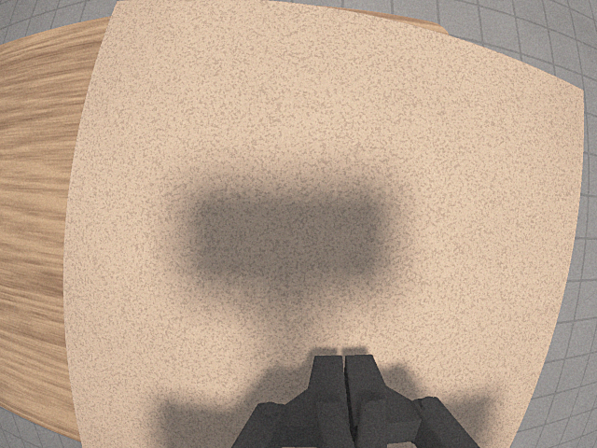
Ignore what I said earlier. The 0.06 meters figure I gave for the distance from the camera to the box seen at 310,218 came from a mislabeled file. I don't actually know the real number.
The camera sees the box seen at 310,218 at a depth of 0.108 meters.
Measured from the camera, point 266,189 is 0.107 meters away.
